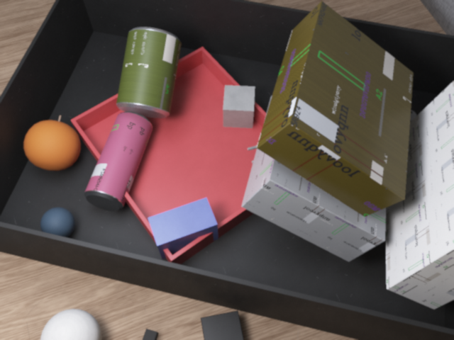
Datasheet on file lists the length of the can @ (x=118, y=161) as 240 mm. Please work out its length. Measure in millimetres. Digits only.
240
